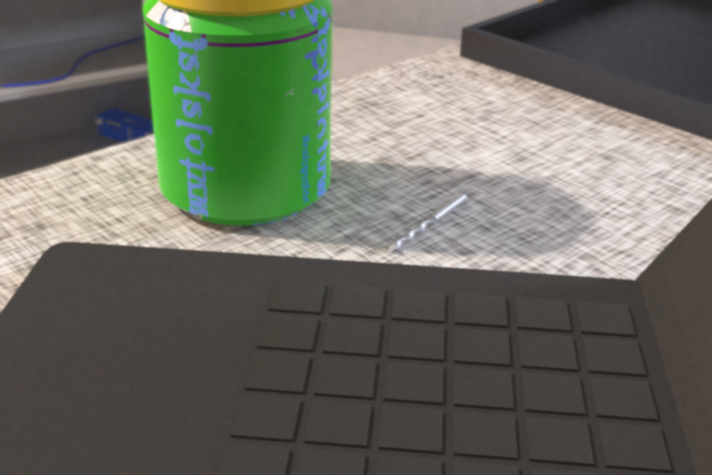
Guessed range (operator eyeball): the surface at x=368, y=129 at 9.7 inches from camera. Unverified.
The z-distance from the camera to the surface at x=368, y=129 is 17.5 inches.
